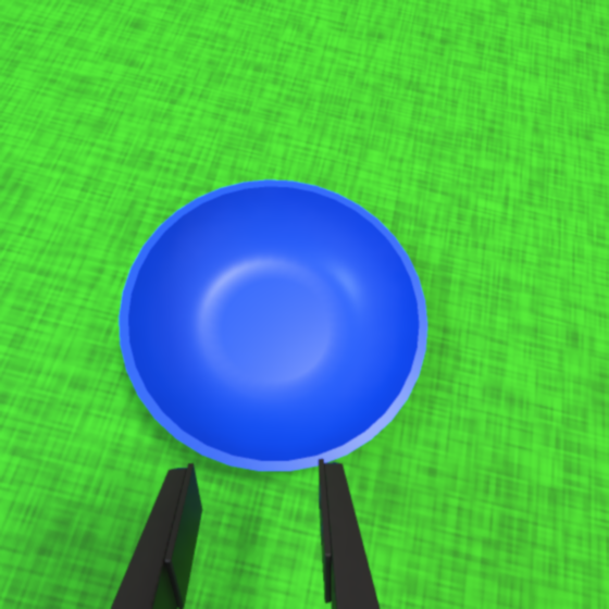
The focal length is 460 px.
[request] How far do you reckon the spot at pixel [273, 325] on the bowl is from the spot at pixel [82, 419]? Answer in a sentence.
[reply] The spot at pixel [273, 325] on the bowl and the spot at pixel [82, 419] are 7.8 cm apart.
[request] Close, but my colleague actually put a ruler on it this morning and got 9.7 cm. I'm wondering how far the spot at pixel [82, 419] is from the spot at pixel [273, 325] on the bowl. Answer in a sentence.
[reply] The direct distance between the spot at pixel [273, 325] on the bowl and the spot at pixel [82, 419] works out to 9.7 cm.
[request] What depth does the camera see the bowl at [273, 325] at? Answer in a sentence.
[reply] Seen from the camera, the bowl at [273, 325] lies at a depth of 22.9 cm.
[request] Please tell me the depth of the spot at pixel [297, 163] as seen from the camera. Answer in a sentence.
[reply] In camera coordinates, the spot at pixel [297, 163] has a depth of 27 cm.
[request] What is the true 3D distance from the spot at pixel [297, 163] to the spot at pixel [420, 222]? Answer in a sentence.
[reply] From the spot at pixel [297, 163] to the spot at pixel [420, 222] it is 7.9 cm.
